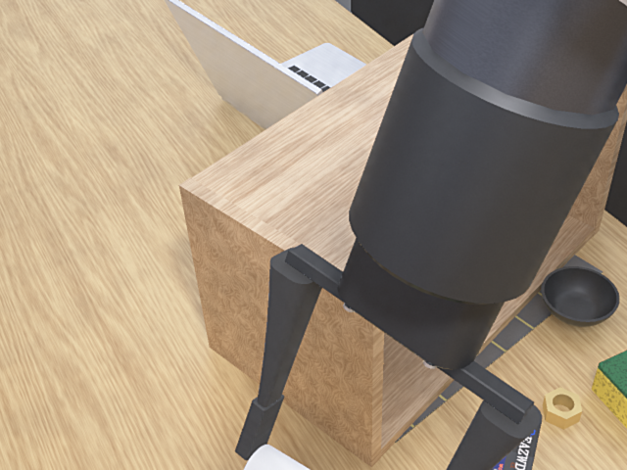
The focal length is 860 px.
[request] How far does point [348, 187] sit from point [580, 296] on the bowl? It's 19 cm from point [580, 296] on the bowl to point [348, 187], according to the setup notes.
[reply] 19 cm
